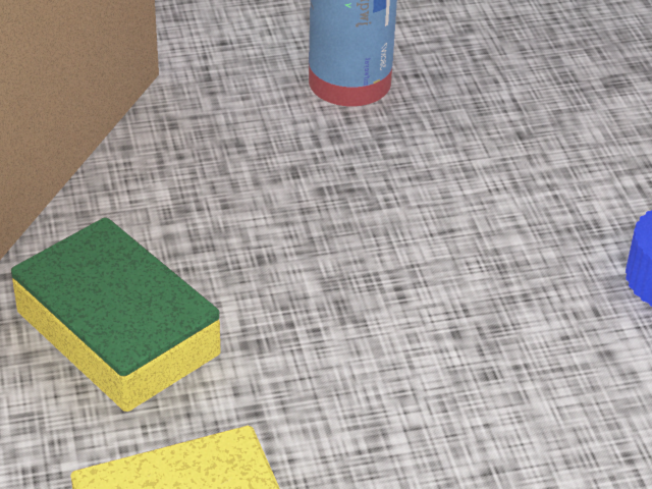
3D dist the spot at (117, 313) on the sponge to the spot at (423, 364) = 15.9 centimeters
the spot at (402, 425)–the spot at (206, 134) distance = 25.3 centimeters
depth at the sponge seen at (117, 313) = 77.3 centimeters
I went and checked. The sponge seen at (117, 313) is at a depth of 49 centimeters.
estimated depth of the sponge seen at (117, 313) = 49 centimeters
